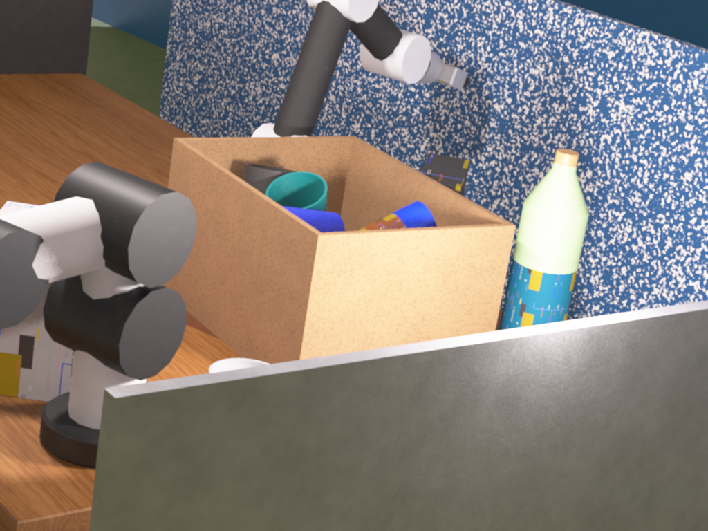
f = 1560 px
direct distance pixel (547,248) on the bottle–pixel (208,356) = 0.47 metres.
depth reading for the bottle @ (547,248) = 2.06 metres.
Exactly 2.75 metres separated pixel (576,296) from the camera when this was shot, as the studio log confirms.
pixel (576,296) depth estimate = 2.75 metres.
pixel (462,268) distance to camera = 2.17 metres.
